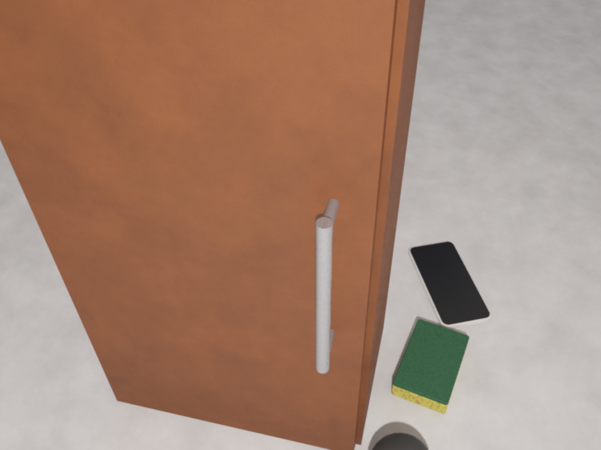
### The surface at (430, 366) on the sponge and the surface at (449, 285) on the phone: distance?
~14.7 centimetres

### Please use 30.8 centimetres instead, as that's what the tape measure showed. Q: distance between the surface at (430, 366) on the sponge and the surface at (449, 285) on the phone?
30.8 centimetres

